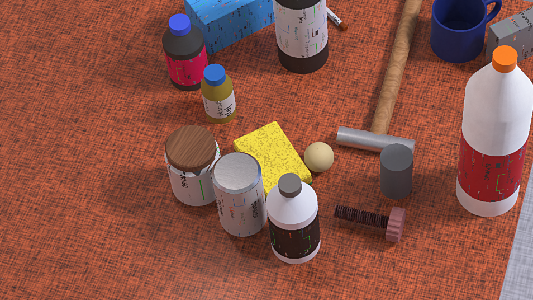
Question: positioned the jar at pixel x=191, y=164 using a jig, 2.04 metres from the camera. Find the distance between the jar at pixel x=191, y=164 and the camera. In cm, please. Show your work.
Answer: Distance from the camera ≈ 204.0 cm (from the question)
Answer: 204.0 cm
